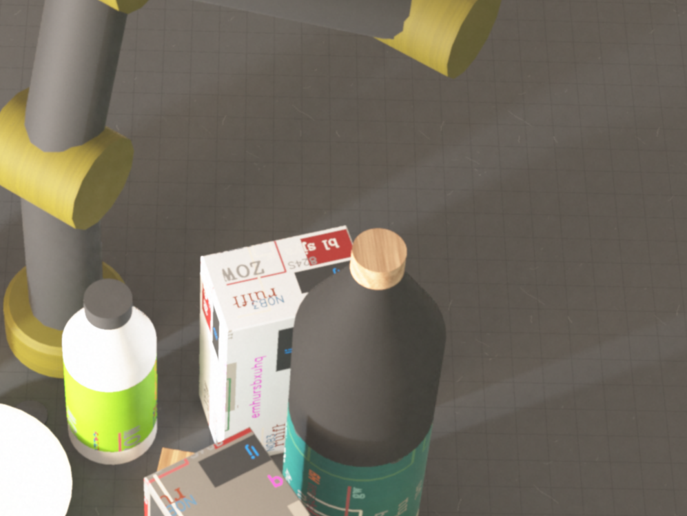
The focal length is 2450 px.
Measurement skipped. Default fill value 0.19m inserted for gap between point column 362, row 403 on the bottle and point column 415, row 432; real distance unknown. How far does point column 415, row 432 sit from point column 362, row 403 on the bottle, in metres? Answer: 0.06
